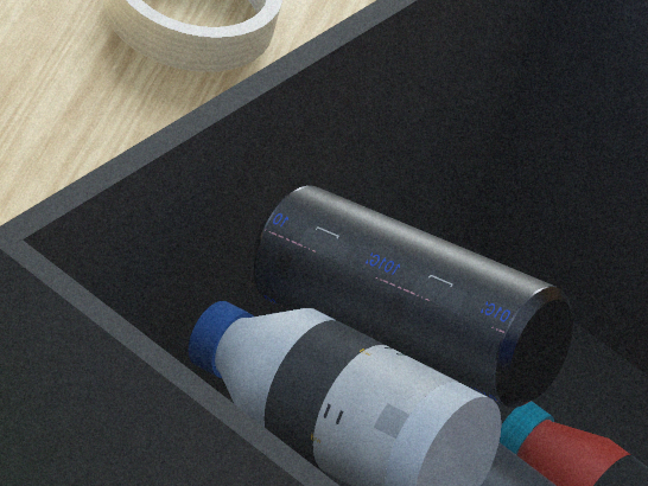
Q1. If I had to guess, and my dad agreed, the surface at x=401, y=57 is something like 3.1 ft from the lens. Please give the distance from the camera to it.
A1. 5.6 ft

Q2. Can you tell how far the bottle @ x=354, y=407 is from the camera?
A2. 5 ft

